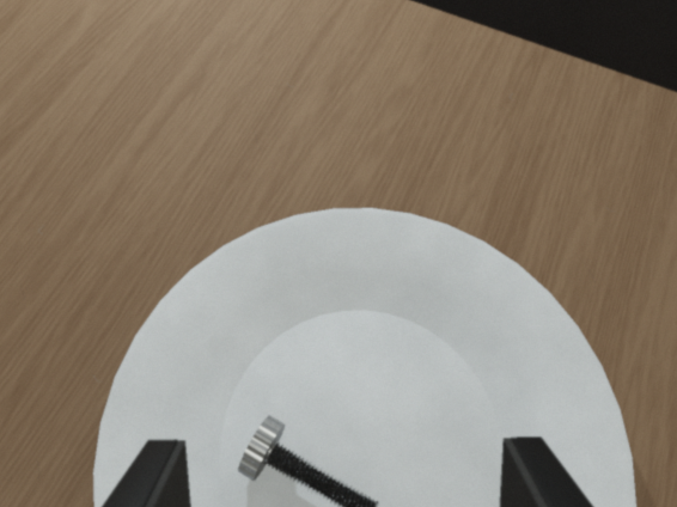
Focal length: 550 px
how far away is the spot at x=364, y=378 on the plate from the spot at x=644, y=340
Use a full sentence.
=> The Euclidean distance from the spot at x=364, y=378 on the plate to the spot at x=644, y=340 measures 13.2 centimeters.
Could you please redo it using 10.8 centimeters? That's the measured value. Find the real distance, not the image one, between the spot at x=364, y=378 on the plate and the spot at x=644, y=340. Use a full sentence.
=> The 3D distance between the spot at x=364, y=378 on the plate and the spot at x=644, y=340 comes to 10.8 centimeters.
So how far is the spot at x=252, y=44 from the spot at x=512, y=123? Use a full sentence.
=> The spot at x=252, y=44 and the spot at x=512, y=123 are 12.9 centimeters apart.
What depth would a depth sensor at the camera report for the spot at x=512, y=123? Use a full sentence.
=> The spot at x=512, y=123 has a depth from the camera of 25.3 centimeters.
